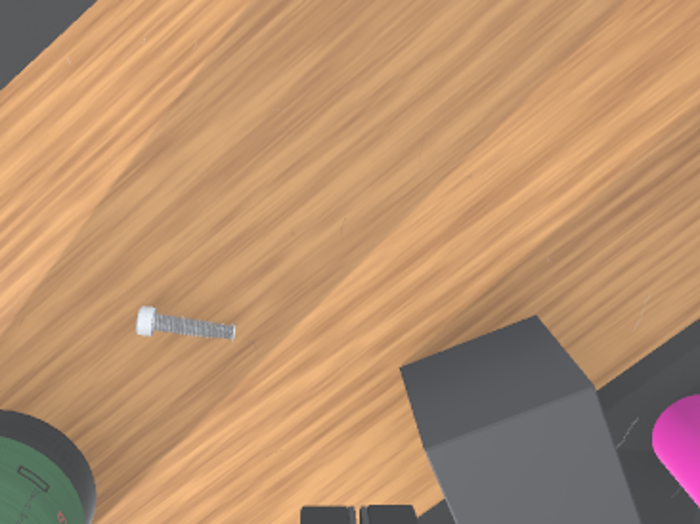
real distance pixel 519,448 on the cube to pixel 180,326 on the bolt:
109 millimetres.
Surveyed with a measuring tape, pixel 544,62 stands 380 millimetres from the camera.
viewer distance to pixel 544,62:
380 millimetres.
